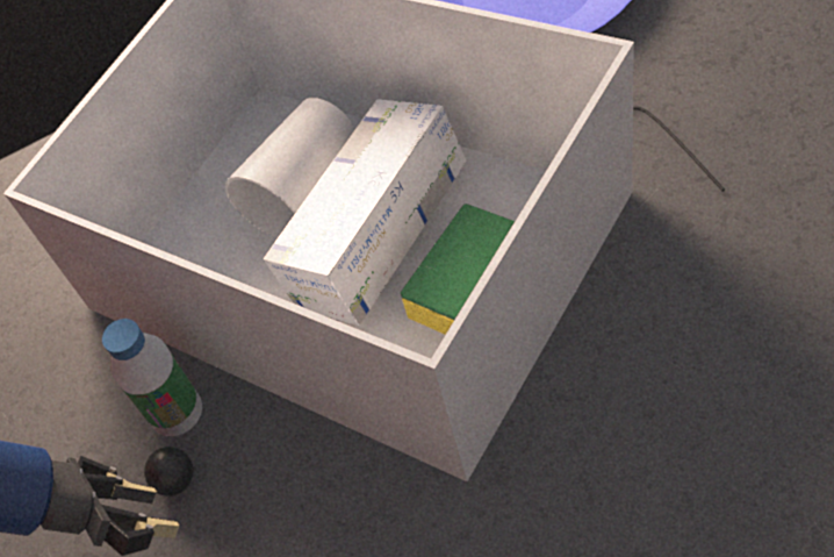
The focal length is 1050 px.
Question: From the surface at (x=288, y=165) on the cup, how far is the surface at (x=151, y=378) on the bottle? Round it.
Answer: about 23 cm

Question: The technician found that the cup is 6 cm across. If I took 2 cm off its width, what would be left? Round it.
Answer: 4 cm

